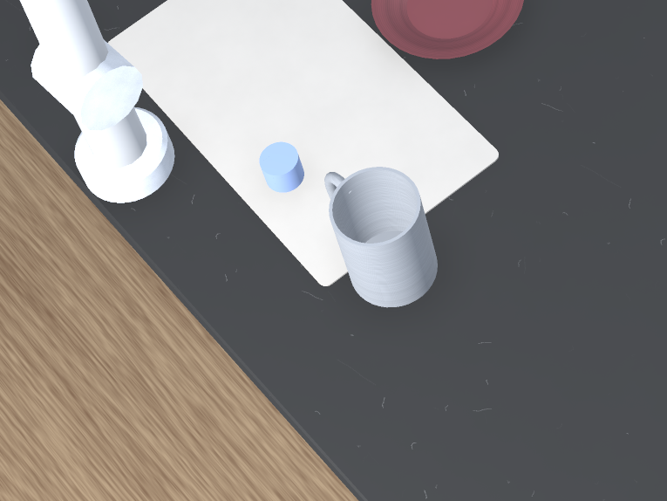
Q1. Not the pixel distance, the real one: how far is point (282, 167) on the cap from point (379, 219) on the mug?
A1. 11 cm

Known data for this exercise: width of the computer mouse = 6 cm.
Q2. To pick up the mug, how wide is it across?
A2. My estimate is 8 cm.

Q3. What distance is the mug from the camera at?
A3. Roughly 180 cm.

